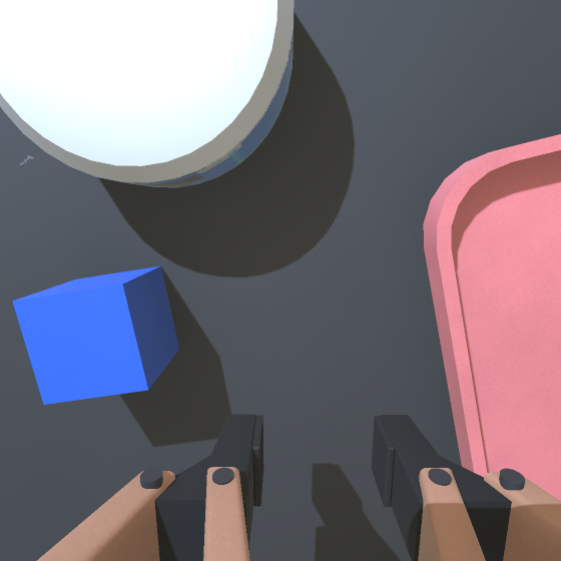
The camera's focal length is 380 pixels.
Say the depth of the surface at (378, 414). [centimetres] 14.9
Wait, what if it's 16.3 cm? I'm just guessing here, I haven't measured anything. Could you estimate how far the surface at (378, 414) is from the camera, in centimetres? 14.9
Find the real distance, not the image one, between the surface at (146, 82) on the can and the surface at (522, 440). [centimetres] 17.8
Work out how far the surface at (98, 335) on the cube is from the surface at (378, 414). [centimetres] 10.7
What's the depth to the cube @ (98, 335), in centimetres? 11
